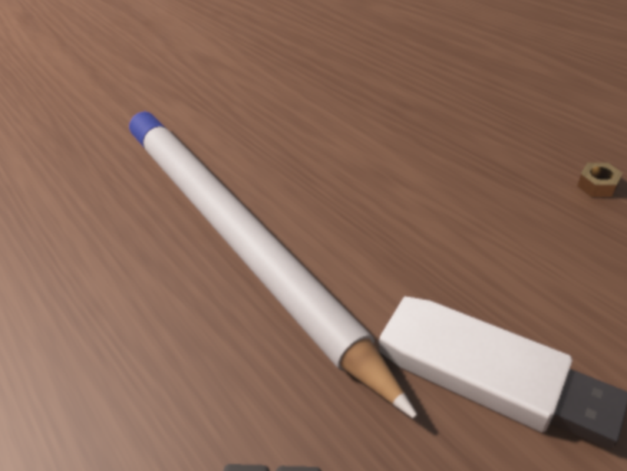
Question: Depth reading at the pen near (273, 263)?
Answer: approximately 14.5 cm

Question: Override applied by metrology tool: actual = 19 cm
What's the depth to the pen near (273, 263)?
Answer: 19 cm

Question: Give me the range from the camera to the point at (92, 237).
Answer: approximately 22.8 cm

